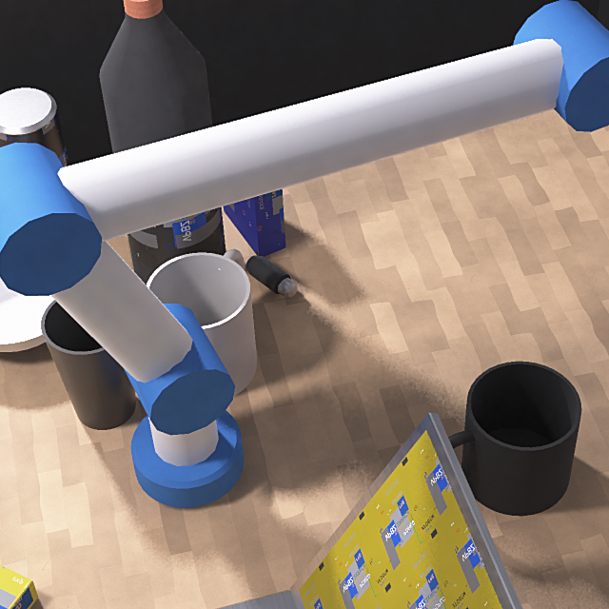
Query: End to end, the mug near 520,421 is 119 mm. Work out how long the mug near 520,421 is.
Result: 119 mm.
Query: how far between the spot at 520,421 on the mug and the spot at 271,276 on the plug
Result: Roughly 262 mm.
